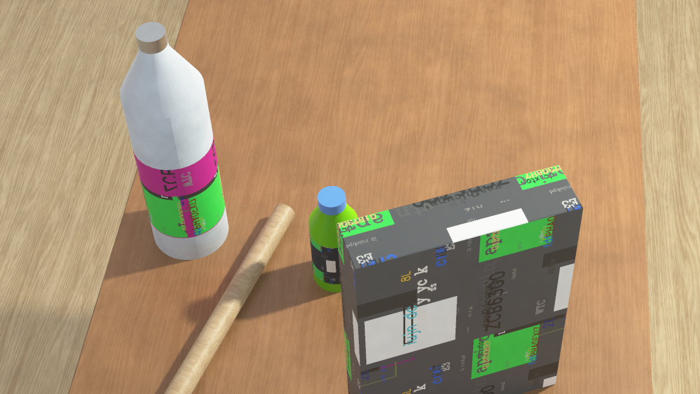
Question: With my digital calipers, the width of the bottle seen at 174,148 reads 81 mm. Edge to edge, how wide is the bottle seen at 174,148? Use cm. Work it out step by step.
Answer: Physical size = 8.1 cm (from the question)
So the width is 8.1 cm.
